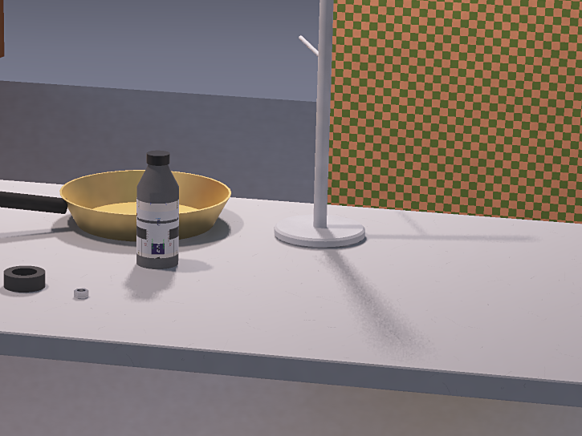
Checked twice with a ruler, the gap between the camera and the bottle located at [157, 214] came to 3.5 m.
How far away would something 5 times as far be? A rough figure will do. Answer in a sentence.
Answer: That would be 17.5 m.
